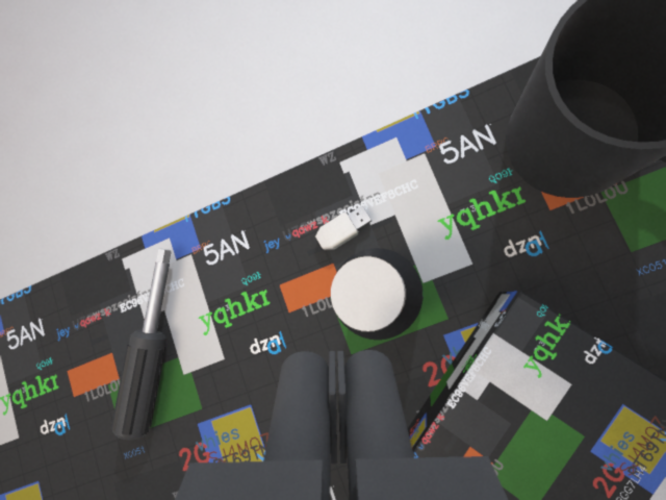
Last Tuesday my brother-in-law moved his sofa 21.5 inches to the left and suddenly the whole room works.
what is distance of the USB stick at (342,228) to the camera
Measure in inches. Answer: The distance from the camera to the USB stick at (342,228) is 11.3 inches.
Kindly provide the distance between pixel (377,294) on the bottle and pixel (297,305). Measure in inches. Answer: A string stretched from pixel (377,294) on the bottle to pixel (297,305) would measure 5.4 inches.
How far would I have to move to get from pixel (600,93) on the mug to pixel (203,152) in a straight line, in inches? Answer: Pixel (600,93) on the mug and pixel (203,152) are 36.5 inches apart.
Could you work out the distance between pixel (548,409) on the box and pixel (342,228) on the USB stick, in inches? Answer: Measured point to point, pixel (548,409) on the box and pixel (342,228) on the USB stick are 6.2 inches apart.
